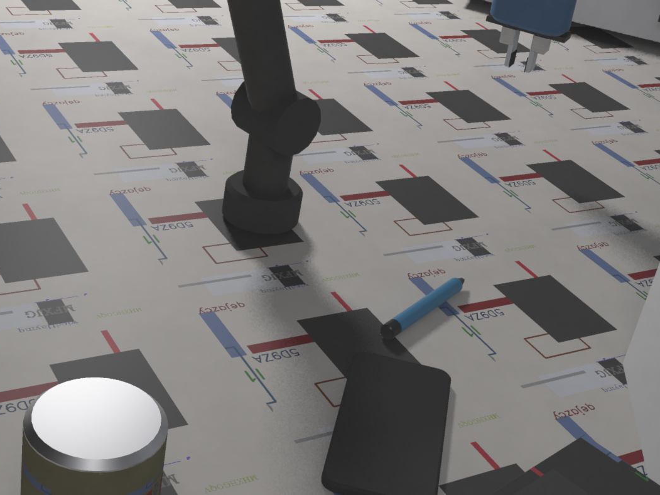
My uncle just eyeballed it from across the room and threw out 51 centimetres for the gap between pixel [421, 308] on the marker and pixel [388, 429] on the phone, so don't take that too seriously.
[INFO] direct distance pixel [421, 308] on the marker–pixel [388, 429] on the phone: 16 centimetres.
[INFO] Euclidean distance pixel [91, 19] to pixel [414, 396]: 80 centimetres.
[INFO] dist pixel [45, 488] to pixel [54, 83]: 74 centimetres.
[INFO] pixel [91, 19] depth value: 140 centimetres.
